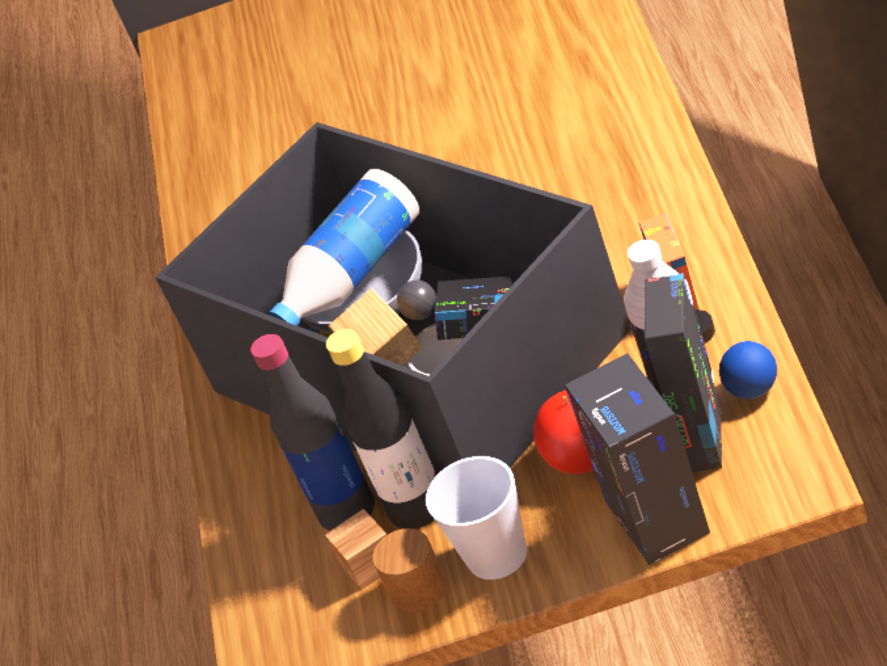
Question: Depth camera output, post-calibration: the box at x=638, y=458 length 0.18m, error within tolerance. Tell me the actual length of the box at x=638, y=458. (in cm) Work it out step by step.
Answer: Physical size = 18.0 cm (as stated)
Answer: 18.0 cm
